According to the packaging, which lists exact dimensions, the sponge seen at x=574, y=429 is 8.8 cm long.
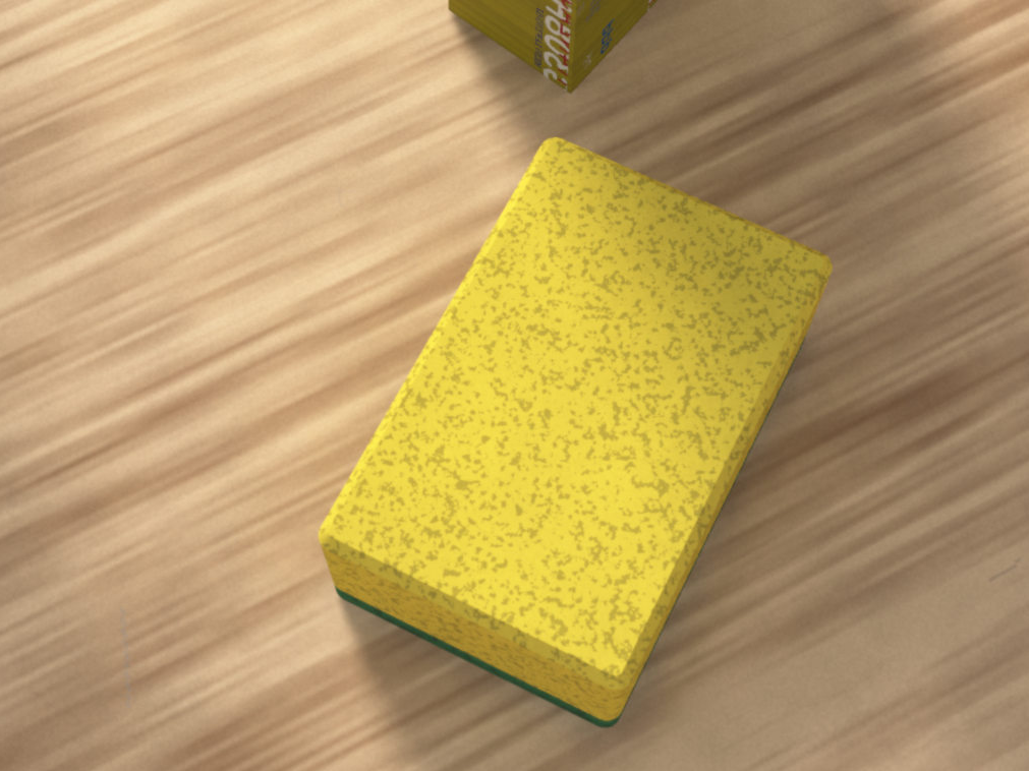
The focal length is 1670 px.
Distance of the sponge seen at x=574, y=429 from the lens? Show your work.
Real span ≈ 8.8 cm (your figure)
Edges: (455, 654), (681, 191)
Apparent span = √((681 - 455)² + (654 - 191)²) = 515 px
Depth = focal length × real span / apparent span = 1670 × 8.8 / 515 = 28.5 cm
